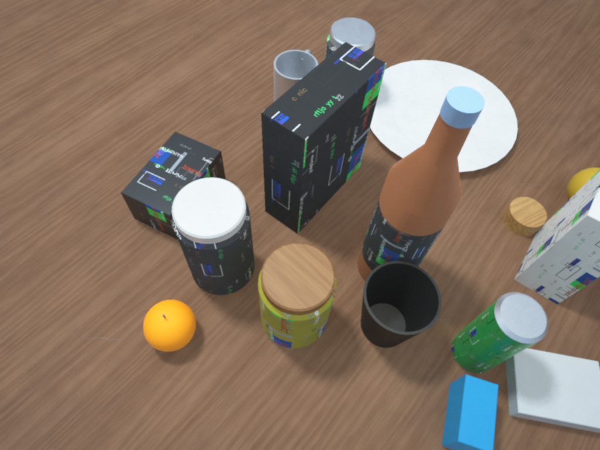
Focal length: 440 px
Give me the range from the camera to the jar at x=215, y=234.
44.3 centimeters
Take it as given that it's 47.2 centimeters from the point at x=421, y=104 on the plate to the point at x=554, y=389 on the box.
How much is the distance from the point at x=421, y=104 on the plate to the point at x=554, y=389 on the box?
47.2 centimeters
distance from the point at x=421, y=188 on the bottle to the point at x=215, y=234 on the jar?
20.2 centimeters
